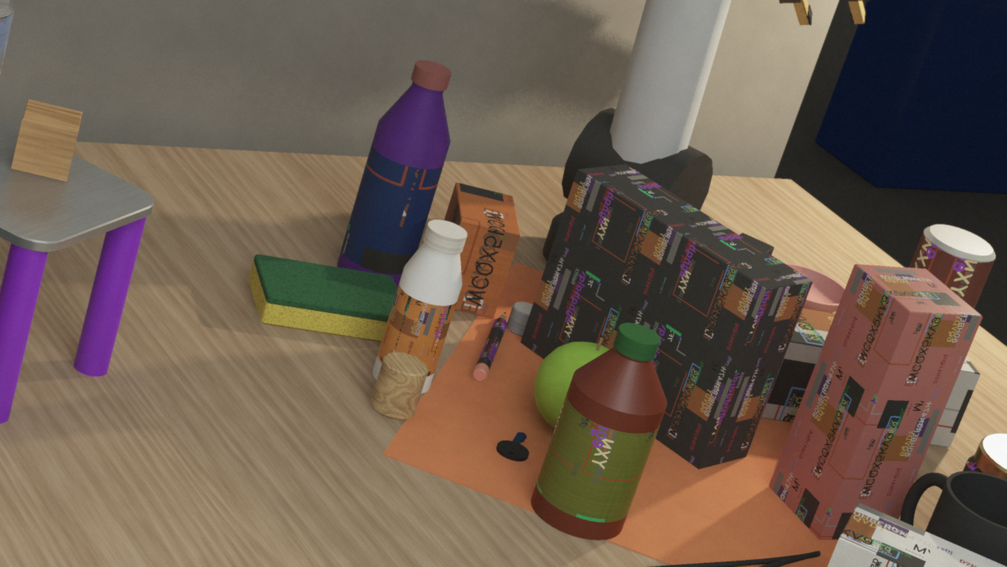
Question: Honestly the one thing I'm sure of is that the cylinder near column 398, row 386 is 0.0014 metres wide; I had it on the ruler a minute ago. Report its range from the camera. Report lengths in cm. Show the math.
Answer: 0.0014 metres can't be right, so I'll go by the picture.
True span ≈ 3.3 cm
Endpoints: (376, 379), (420, 392)
Span in the image = √((420 − 376)² + (392 − 379)²) = 46 px
Focal length ≈ 2360 px
Distance = focal length × true span / span in the image = 2360 × 3.3 / 46 = 169.3 cm
